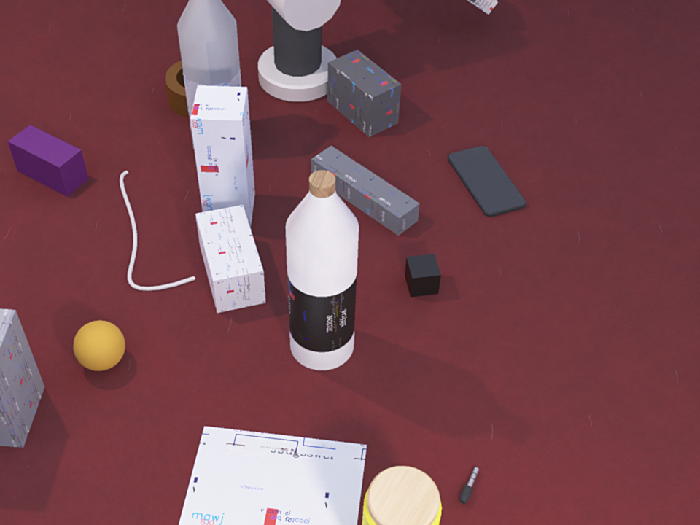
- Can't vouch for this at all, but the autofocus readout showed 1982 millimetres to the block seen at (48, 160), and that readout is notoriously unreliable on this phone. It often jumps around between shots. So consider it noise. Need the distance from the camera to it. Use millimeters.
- Measured from the camera, the block seen at (48, 160) is 1454 millimetres away.
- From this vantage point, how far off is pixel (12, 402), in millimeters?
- The camera sees pixel (12, 402) at a depth of 1141 millimetres.
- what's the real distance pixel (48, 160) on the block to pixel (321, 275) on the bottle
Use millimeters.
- The vector from pixel (48, 160) on the block to pixel (321, 275) on the bottle has a length of 562 millimetres.
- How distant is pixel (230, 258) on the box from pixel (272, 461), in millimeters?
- The distance from pixel (230, 258) on the box to pixel (272, 461) is 296 millimetres.
